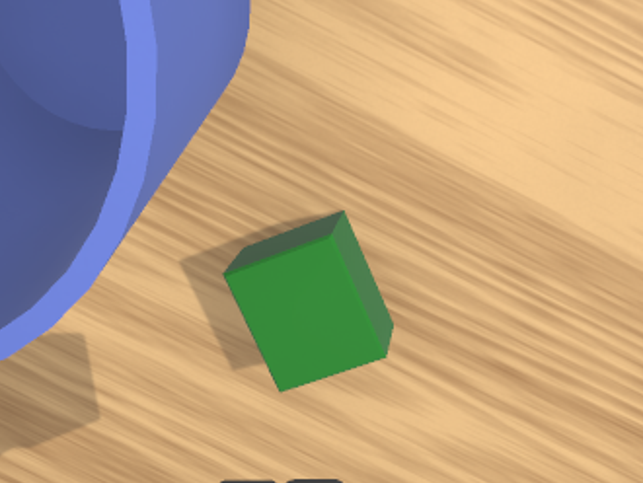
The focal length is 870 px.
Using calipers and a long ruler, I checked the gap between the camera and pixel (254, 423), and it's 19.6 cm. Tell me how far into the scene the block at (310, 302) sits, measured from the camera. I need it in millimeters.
166 millimetres.
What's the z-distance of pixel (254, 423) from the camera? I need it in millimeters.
That's 196 millimetres.
